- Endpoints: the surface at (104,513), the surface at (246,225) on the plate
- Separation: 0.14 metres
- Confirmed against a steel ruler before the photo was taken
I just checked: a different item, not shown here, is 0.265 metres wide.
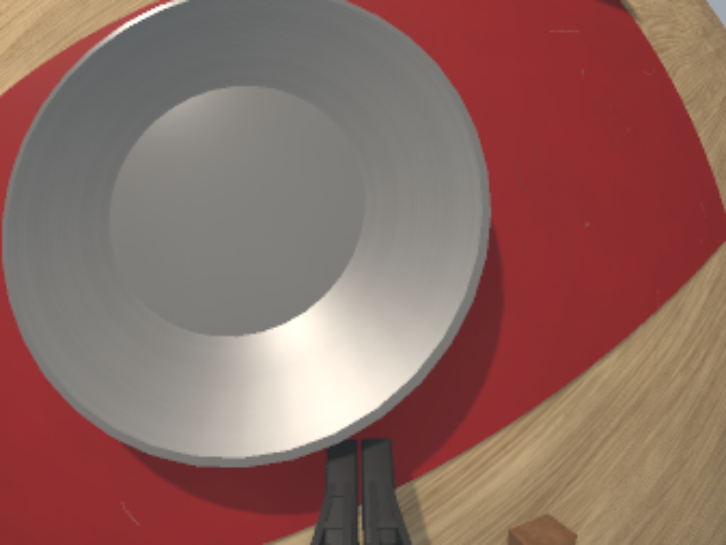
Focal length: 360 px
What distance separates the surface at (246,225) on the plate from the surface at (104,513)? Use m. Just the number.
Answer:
0.14
